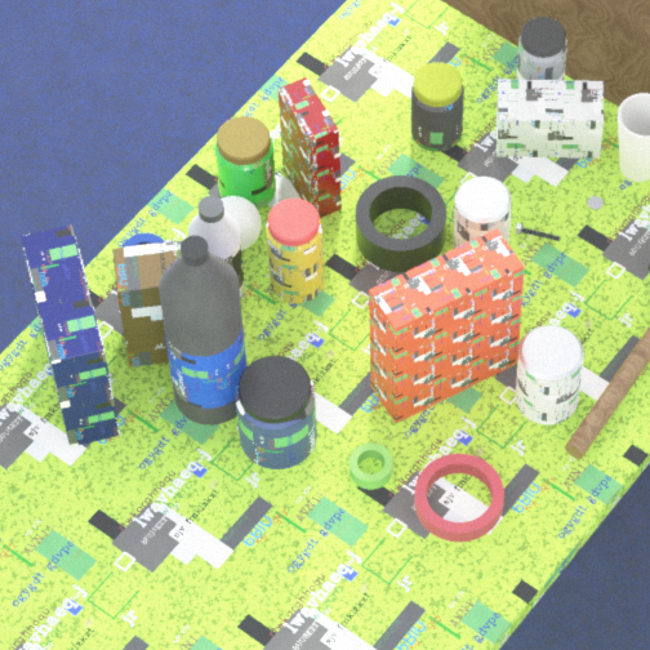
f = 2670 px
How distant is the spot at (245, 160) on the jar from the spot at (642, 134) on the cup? 50 centimeters
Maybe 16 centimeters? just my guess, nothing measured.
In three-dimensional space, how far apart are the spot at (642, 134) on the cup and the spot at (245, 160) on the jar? 50 centimeters
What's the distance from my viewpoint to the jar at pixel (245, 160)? 318 centimeters
